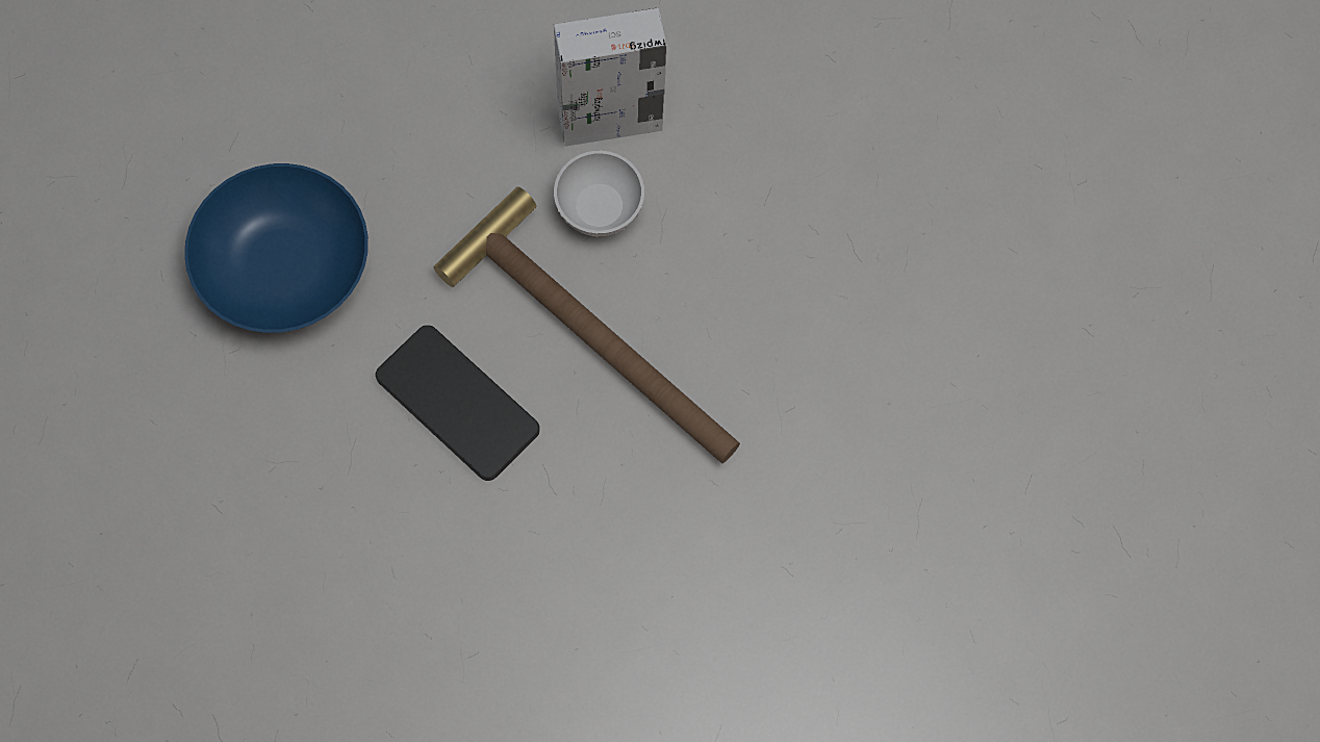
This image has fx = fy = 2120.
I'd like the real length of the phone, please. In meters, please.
0.15 meters

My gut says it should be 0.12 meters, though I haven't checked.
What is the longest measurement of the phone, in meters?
0.15 meters

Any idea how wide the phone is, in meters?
0.07 meters

